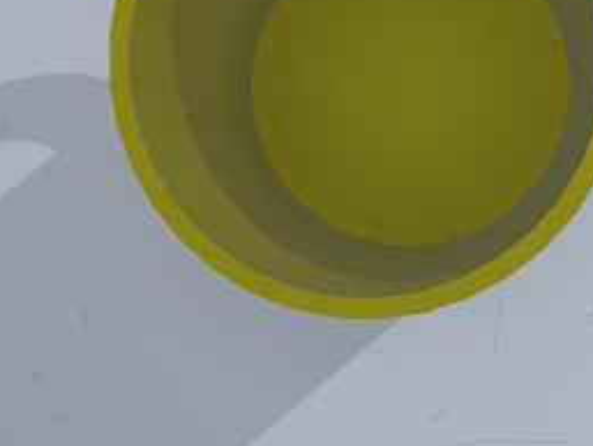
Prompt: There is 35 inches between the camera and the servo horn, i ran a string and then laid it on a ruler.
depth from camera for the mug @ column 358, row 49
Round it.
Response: about 11 inches

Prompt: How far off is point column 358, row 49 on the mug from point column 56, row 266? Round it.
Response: about 3 inches

